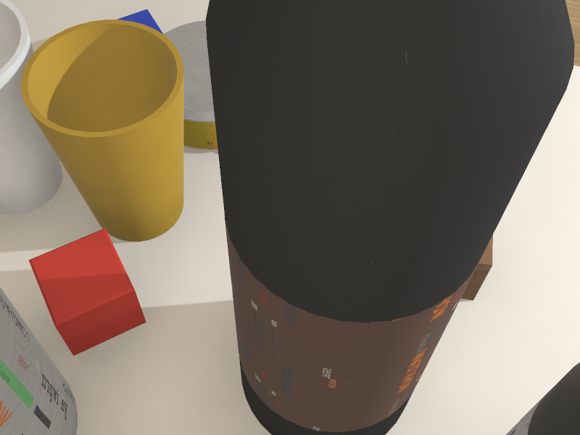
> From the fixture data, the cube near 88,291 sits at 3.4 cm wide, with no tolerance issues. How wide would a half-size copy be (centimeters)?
1.7
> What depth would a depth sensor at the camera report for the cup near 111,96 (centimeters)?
32.4
